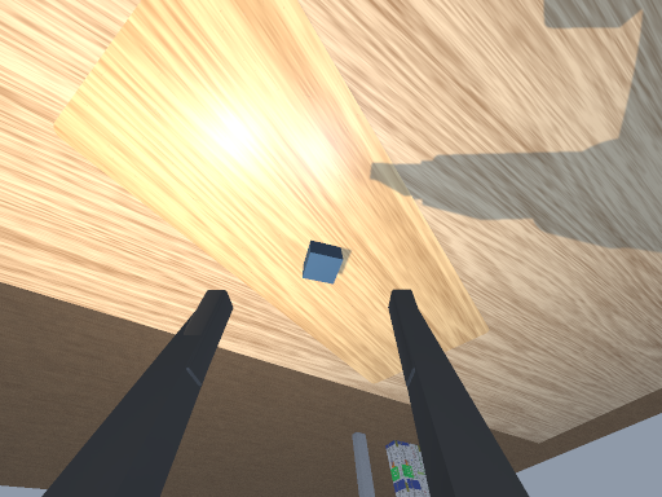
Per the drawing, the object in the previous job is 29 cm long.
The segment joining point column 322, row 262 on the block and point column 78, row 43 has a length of 30 cm.
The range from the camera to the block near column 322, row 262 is 30 cm.
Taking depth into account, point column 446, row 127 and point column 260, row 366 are 185 cm apart.
